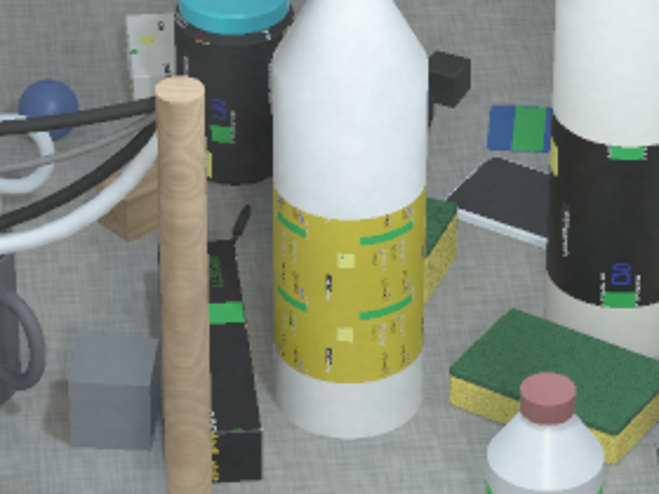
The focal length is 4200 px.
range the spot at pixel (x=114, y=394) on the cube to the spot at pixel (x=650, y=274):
33 centimetres
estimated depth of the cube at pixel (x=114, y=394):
243 centimetres
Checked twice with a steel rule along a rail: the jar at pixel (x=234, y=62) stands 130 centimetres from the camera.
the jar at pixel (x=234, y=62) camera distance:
130 centimetres
